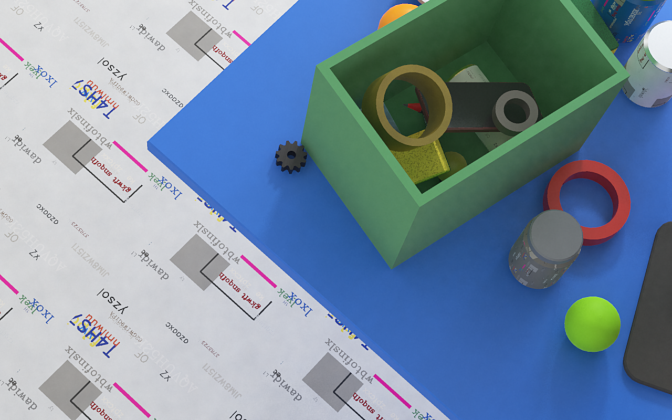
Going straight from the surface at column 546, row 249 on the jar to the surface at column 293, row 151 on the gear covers 0.34 m.
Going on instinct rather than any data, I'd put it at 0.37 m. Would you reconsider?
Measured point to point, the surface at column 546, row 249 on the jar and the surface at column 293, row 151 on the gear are 0.34 m apart.
